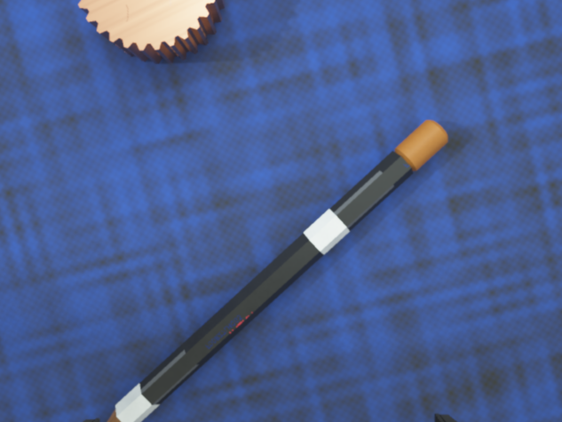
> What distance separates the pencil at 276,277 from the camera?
0.149 m
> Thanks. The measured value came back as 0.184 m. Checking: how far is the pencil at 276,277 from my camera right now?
0.184 m
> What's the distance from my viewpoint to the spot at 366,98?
0.189 m
